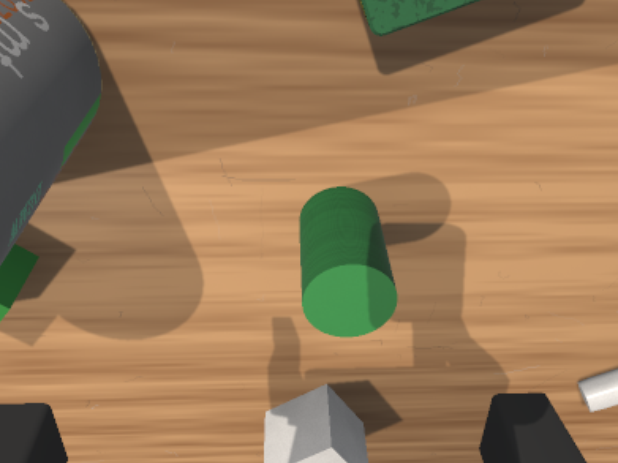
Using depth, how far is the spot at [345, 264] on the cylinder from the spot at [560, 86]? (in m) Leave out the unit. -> 0.102
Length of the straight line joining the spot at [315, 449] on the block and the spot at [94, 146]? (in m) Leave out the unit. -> 0.16
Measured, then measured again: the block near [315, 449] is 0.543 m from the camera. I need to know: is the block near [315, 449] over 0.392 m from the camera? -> yes
